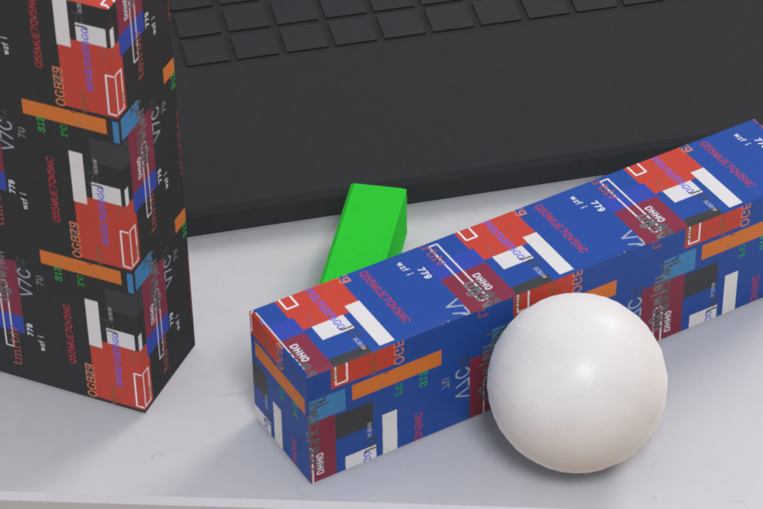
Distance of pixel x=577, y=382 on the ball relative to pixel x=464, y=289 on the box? 5.7cm
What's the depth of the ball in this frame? 82.6cm
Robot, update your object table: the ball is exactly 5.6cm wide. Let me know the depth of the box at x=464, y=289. 86.5cm
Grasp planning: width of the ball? 5.6cm
